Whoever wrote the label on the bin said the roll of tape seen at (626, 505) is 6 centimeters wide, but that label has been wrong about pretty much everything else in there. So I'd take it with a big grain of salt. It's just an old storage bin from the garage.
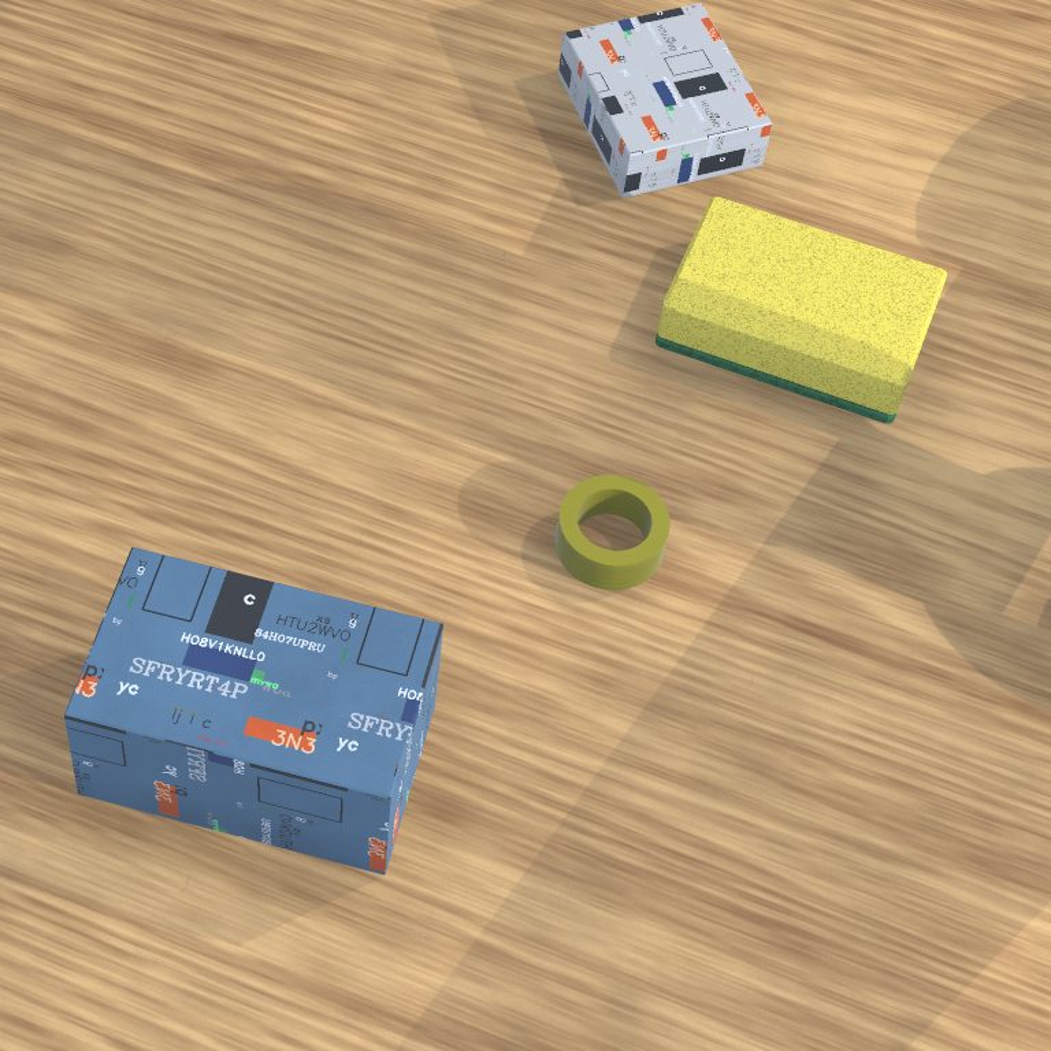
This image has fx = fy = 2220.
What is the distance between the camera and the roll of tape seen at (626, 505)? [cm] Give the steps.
Physical size ≈ 4.6 cm
Endpoints: (559, 519), (665, 545)
Size in pixels = √((665 − 559)² + (545 − 519)²) = 109 px
Distance = focal length × physical size ÷ size in pixels = 2220 × 4.6 ÷ 109 = 93.7 cm
